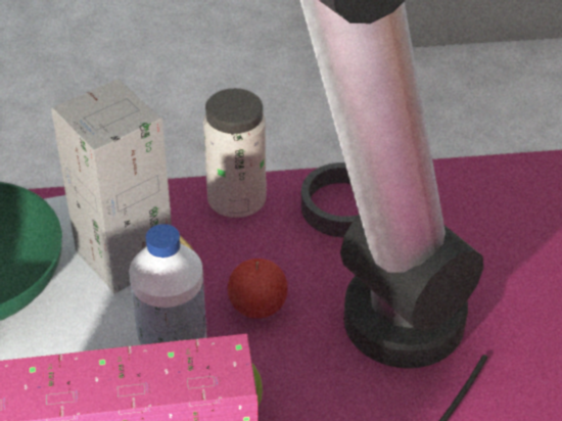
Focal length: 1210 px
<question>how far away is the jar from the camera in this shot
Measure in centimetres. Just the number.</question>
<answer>122.8</answer>
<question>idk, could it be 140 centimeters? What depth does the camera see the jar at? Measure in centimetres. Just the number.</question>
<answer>122.8</answer>
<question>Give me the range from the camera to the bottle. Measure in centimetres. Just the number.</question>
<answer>108.8</answer>
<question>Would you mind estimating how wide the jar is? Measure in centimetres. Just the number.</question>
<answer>6.1</answer>
